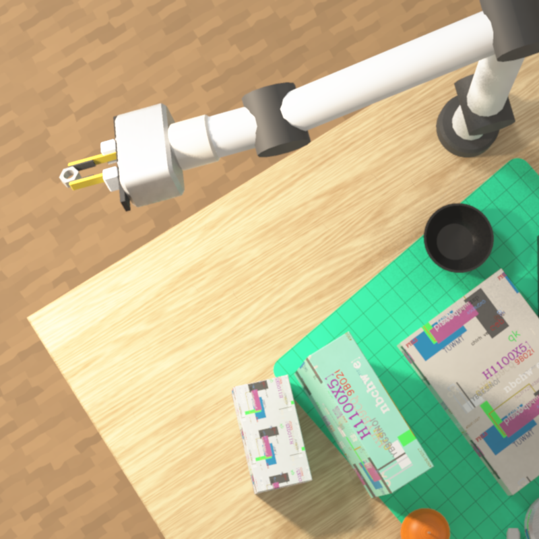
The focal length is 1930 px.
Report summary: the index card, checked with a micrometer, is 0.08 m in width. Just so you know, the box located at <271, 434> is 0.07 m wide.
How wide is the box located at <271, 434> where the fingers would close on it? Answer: 0.07 m
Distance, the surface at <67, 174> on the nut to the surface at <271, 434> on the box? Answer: 0.43 m
